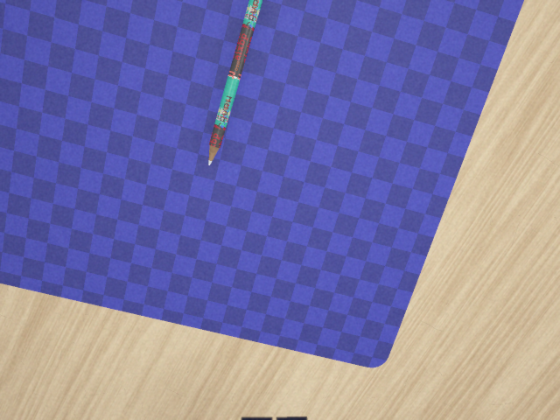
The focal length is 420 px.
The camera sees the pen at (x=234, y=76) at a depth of 29.9 centimetres.
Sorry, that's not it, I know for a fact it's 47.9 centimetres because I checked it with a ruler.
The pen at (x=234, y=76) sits 47.9 centimetres from the camera.
